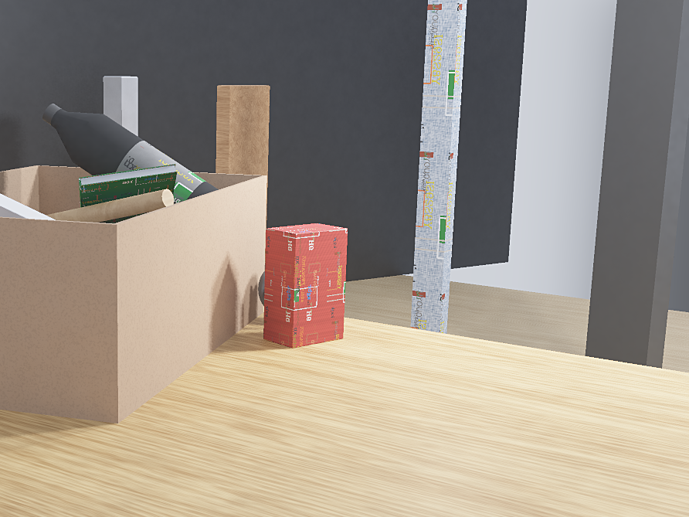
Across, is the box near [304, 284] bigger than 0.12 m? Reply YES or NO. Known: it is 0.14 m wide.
YES
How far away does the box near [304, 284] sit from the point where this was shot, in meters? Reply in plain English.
The camera is 1.84 m from the box near [304, 284].
